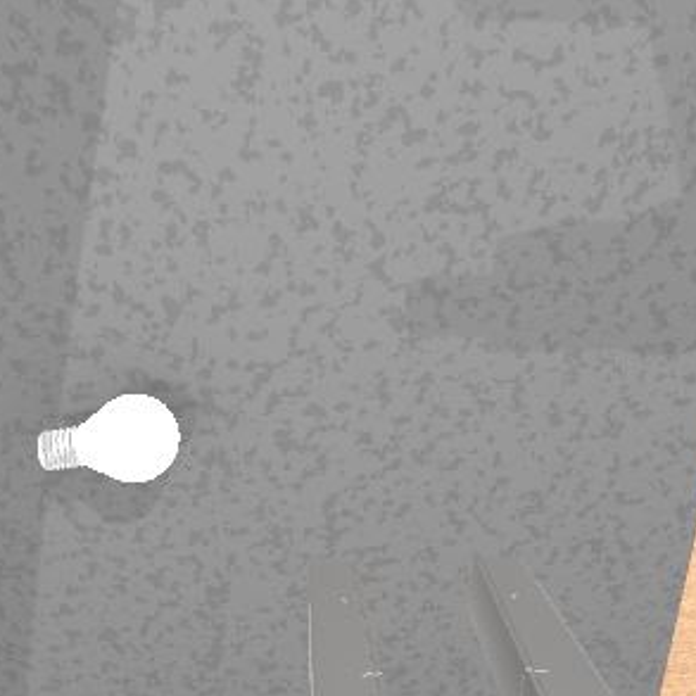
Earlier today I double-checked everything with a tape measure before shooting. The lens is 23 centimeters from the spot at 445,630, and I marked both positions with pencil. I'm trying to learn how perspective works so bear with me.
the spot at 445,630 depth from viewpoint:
23 centimeters
